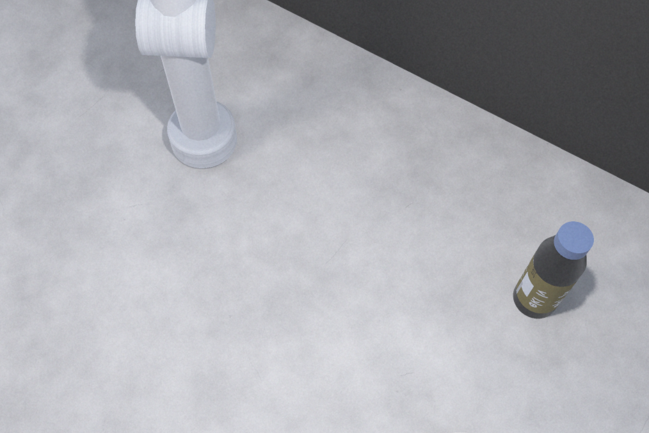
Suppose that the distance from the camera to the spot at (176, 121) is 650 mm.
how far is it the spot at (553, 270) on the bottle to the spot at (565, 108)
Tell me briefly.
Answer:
Straight line: 169 mm.
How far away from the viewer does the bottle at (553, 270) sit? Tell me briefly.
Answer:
528 mm from the camera.
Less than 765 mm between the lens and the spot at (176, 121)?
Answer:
Yes
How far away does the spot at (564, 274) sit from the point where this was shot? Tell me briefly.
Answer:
That's 527 mm.
